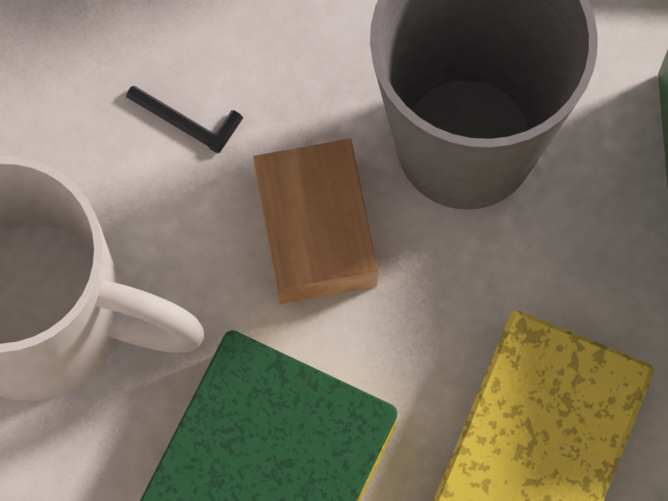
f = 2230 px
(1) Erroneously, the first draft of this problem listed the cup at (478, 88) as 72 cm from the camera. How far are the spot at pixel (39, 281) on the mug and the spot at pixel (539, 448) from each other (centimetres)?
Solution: 20.3 centimetres.
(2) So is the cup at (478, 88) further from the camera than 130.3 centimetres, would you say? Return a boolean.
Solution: False
